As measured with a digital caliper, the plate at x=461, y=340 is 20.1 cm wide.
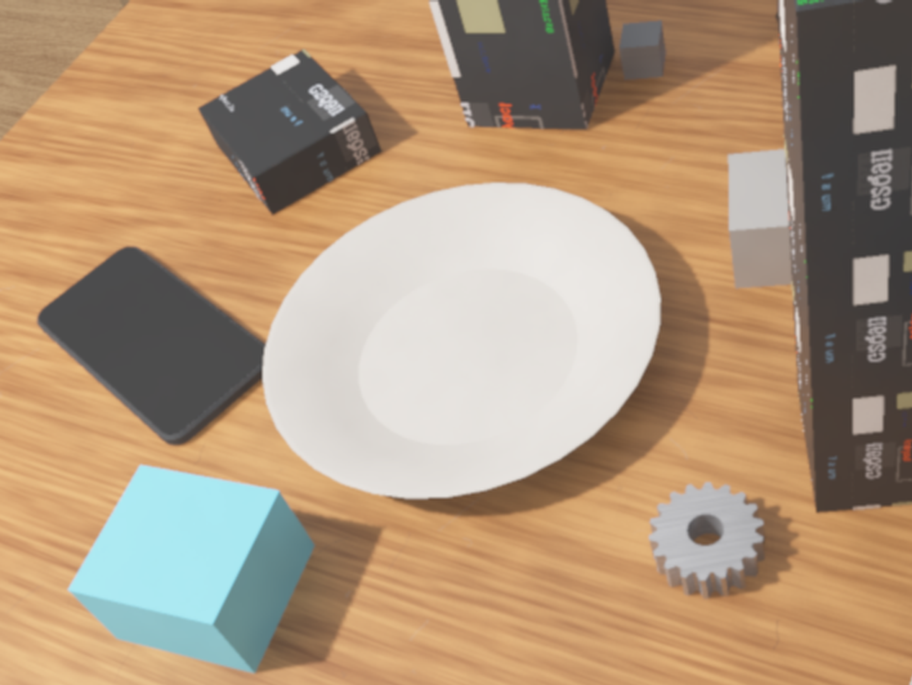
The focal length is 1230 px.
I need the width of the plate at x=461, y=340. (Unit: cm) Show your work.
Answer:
Physical size = 20.1 cm (your figure)
There's nothing to calculate: the width is 20.1 cm.
